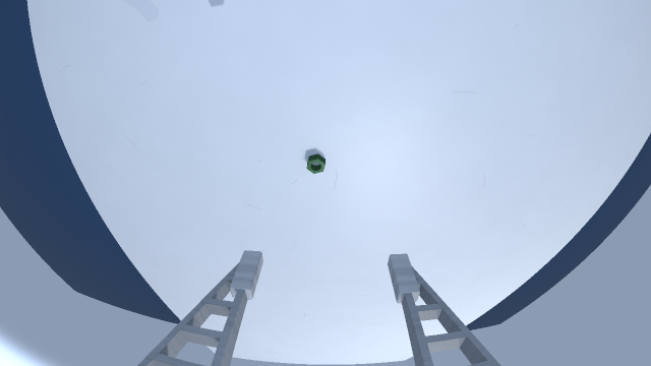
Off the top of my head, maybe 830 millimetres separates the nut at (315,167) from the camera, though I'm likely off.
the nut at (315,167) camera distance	260 millimetres.
